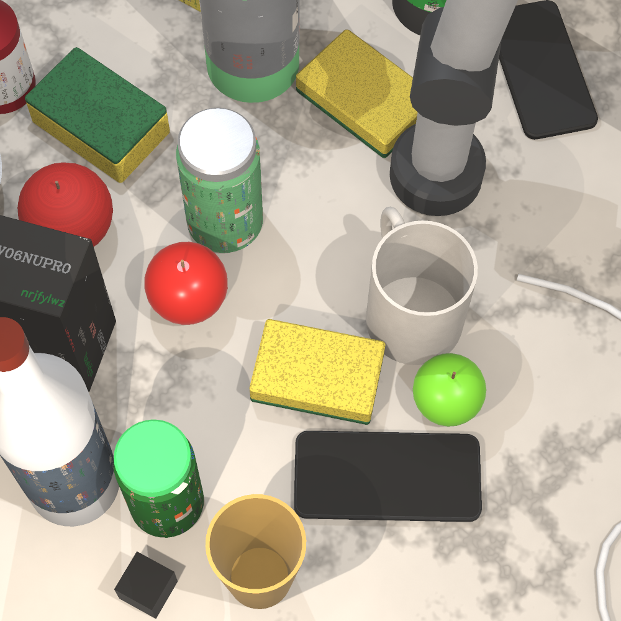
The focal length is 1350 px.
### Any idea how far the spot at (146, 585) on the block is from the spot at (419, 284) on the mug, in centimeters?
35.3 centimetres

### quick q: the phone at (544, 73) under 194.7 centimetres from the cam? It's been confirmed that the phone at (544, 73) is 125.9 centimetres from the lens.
yep

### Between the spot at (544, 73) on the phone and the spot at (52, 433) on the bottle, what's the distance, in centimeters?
60.6 centimetres

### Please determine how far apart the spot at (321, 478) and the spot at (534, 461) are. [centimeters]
17.6 centimetres

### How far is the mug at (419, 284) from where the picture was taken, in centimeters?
117.4 centimetres

